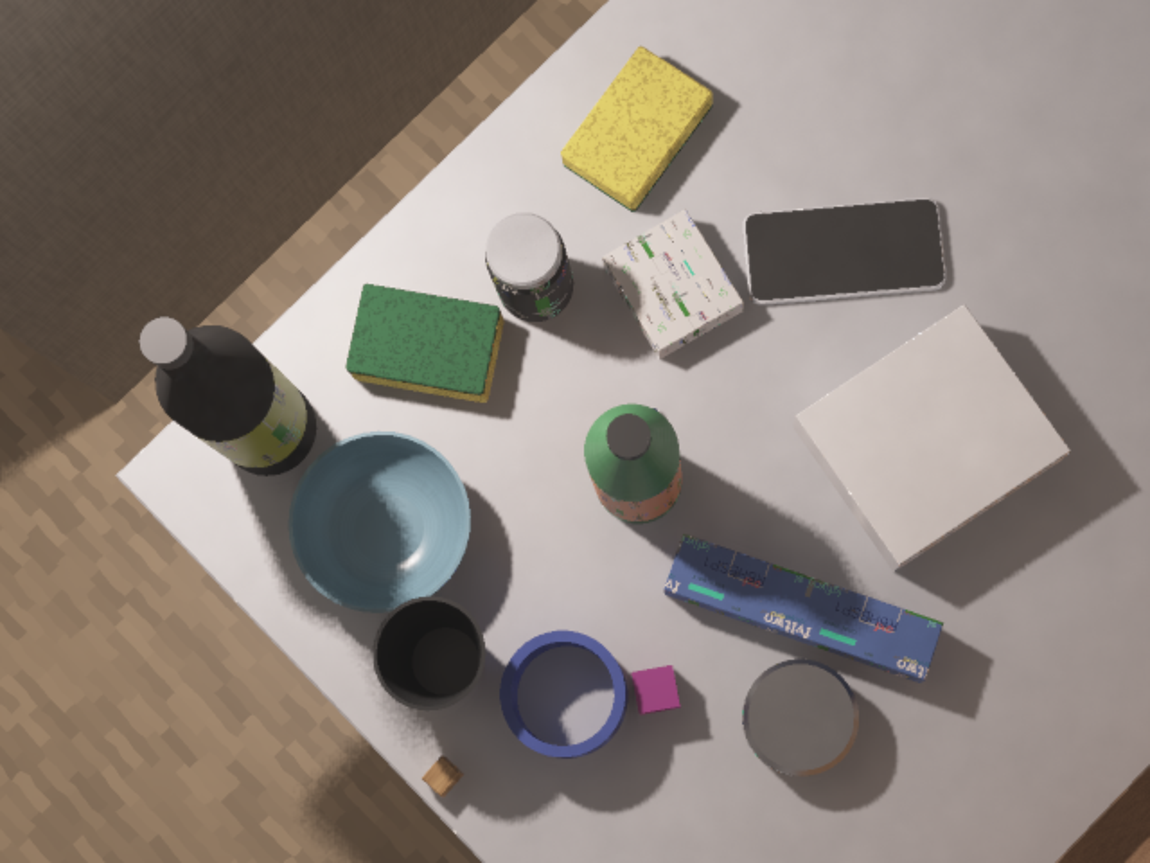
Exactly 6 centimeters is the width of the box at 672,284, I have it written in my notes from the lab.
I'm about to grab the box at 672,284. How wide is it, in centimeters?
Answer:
6 centimeters wide.
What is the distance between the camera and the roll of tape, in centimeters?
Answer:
It's 111 centimeters away.
